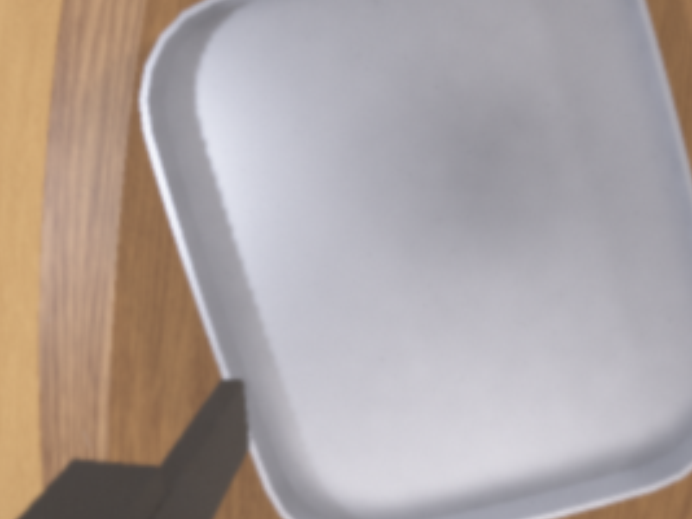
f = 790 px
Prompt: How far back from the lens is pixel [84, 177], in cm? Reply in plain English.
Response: Looks like 42.6 cm.

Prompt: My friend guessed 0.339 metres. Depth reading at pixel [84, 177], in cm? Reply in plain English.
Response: Approximately 42.6 cm.

